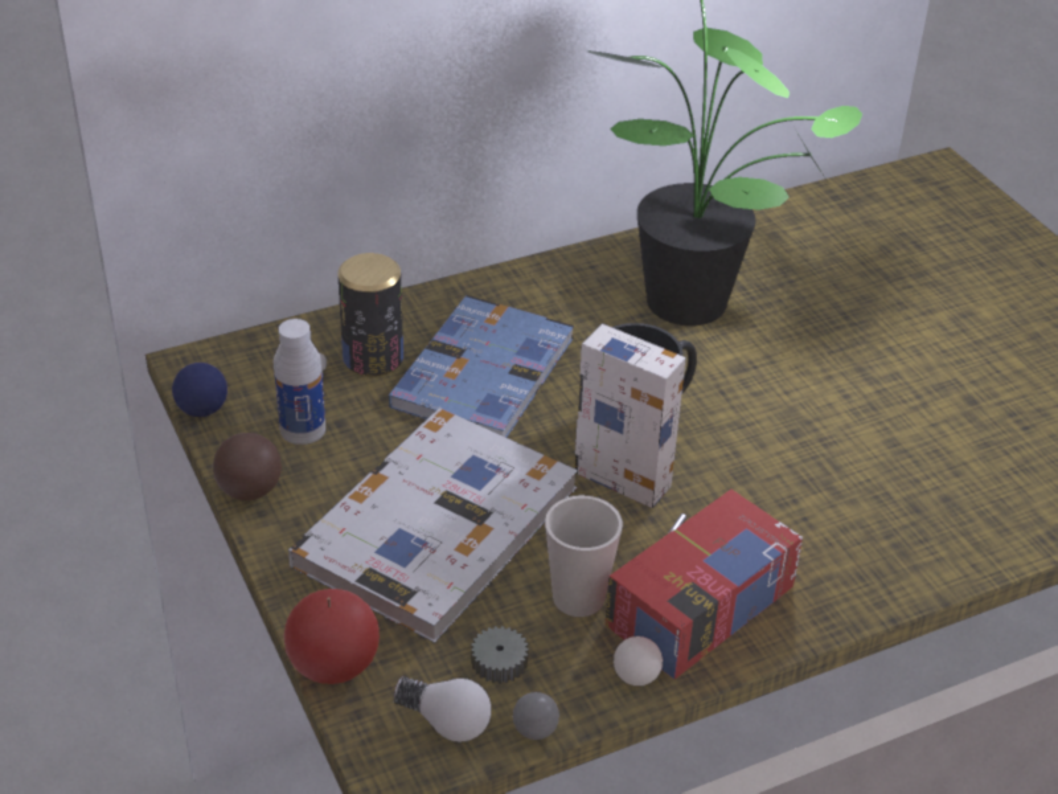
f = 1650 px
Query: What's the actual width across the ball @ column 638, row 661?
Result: 0.04 metres
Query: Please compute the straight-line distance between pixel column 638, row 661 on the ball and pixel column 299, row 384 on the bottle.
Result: 0.45 metres
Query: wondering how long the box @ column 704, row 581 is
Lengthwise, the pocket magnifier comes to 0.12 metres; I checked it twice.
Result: 0.18 metres
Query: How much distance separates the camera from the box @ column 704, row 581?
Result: 1.48 metres
